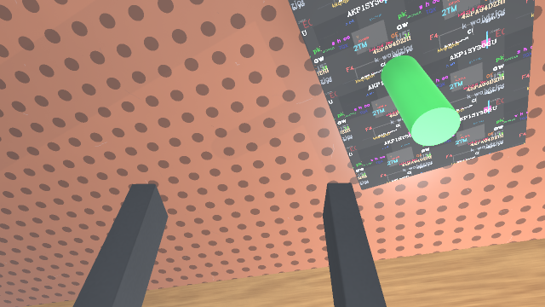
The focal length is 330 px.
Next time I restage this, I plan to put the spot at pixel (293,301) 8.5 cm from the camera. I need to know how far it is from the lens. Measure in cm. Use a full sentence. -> Measured from the camera, the spot at pixel (293,301) is 63.1 cm away.
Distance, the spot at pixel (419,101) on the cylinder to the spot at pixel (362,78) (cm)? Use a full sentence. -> In the real scene, the spot at pixel (419,101) on the cylinder and the spot at pixel (362,78) are separated by 7.2 cm, point to point.
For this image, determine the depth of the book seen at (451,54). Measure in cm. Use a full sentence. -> The camera sees the book seen at (451,54) at a depth of 26.4 cm.
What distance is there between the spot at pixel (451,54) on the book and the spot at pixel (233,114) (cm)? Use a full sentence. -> The Euclidean distance from the spot at pixel (451,54) on the book to the spot at pixel (233,114) measures 19.7 cm.
